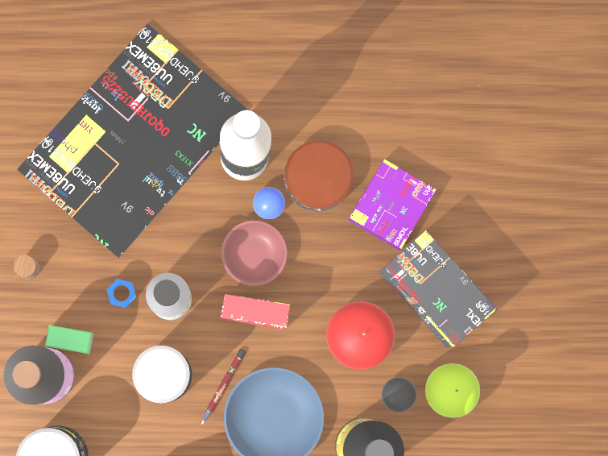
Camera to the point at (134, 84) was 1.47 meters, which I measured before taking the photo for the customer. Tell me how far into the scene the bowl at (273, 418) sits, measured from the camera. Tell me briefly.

1.45 meters.

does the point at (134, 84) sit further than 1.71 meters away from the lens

nope

